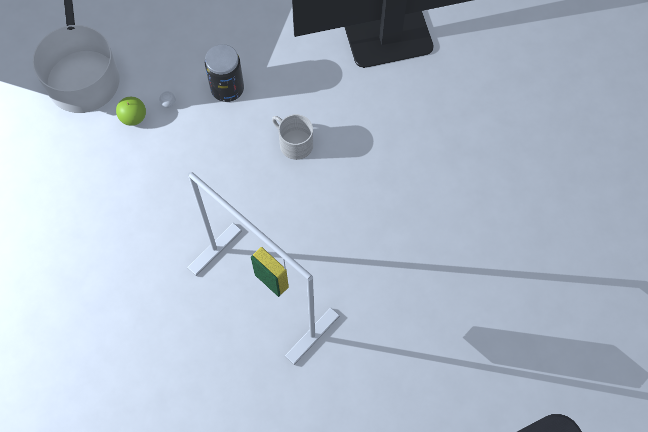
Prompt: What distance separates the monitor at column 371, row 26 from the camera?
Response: The monitor at column 371, row 26 sits about 2.43 m away.

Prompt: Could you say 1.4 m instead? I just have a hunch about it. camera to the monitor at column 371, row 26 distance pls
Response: That's 2.43 m.

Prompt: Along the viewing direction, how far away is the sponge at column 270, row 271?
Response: Depth: 1.8 m.

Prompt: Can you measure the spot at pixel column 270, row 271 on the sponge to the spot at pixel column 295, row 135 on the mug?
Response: Just about 0.6 m.

